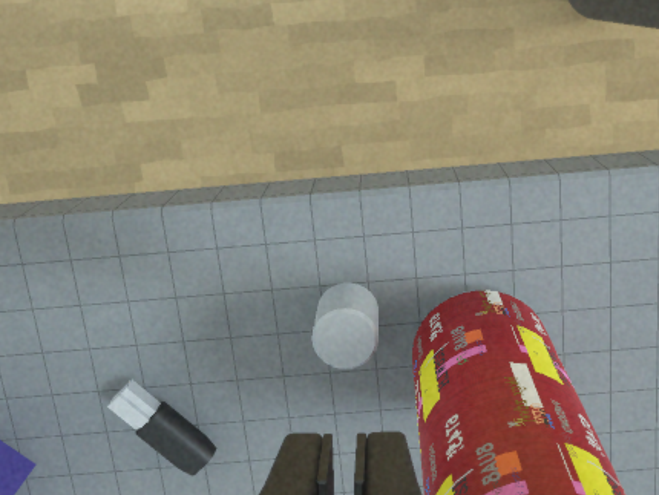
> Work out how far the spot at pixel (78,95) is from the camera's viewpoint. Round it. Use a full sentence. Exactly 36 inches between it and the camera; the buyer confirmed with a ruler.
In camera coordinates, the spot at pixel (78,95) has a depth of 36 inches.
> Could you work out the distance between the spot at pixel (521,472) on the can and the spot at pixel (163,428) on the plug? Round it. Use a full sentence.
The distance from the spot at pixel (521,472) on the can to the spot at pixel (163,428) on the plug is 6 inches.
